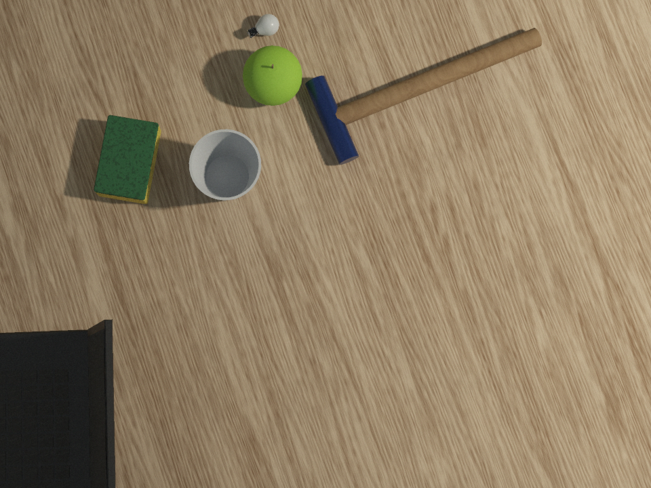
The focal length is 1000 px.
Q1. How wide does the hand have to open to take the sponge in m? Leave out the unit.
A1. 0.07

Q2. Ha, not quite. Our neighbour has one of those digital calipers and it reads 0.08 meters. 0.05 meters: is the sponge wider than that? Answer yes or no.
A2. Yes.

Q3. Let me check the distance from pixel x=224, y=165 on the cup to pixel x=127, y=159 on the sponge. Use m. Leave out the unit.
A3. 0.14

